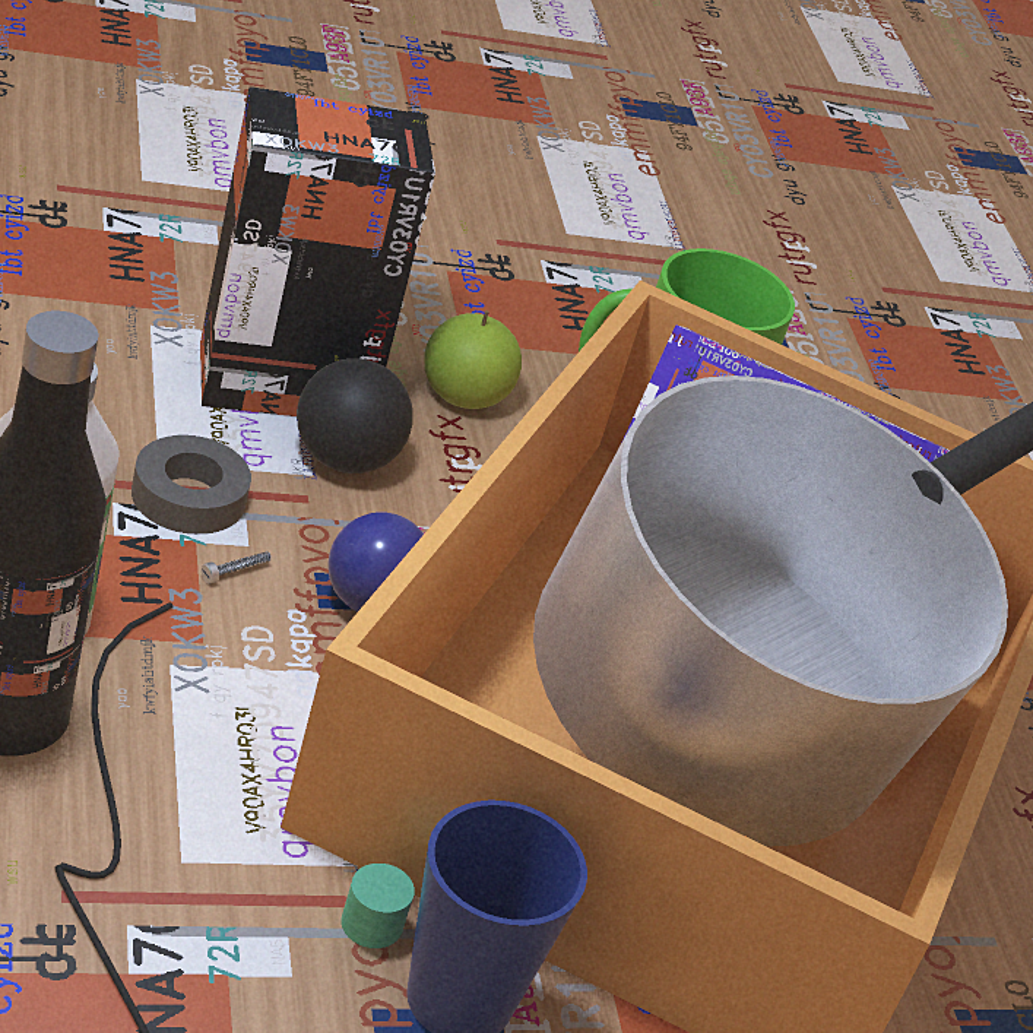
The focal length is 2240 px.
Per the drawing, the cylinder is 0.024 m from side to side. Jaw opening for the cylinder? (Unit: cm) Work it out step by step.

Real span ~ 2.4 cm (from the question)
No estimate is needed, so the answer is 2.4 cm.
